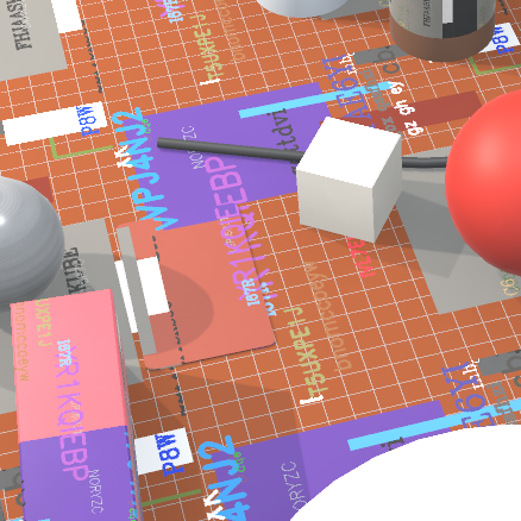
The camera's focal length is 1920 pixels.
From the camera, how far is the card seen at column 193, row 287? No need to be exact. approximately 81 cm
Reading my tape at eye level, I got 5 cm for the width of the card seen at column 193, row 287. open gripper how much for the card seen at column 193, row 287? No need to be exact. 5 cm
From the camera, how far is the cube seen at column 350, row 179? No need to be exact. approximately 76 cm
